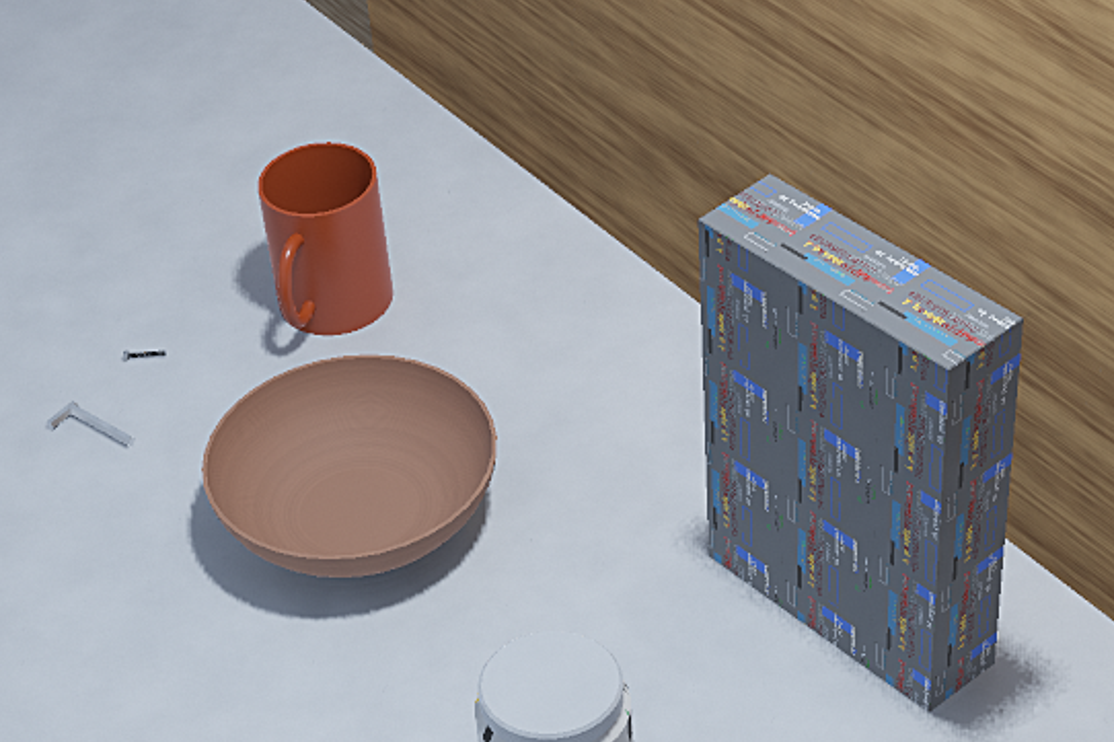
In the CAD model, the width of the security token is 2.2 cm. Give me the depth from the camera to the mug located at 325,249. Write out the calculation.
Real size ≈ 8.2 cm
Opposite edges: (269, 248), (383, 229)
Size in pixels = √((383 - 269)² + (248 - 229)²) = 116 px
Focal length ≈ 2610 px
Distance from the camera = focal length × real size / size in pixels = 2610 × 8.2 / 116 = 184.5 cm
